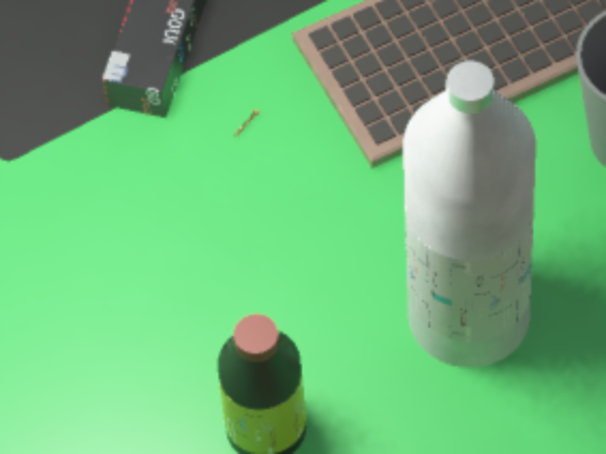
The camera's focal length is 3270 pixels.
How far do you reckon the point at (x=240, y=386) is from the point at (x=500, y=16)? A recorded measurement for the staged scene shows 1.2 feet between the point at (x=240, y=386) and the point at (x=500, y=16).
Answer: 1.2 feet
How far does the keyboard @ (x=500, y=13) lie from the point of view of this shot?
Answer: 7.2 feet
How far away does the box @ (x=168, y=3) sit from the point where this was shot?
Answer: 7.1 feet
